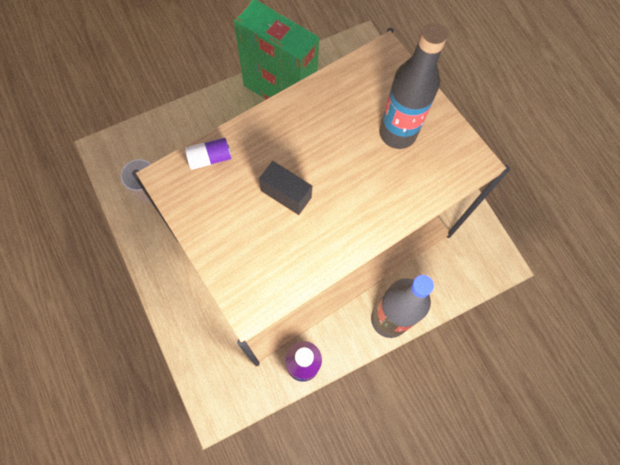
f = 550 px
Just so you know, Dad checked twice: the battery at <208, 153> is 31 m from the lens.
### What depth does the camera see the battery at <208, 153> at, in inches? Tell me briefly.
Roughly 31 inches. The 31 m figure must have the wrong number or unit.

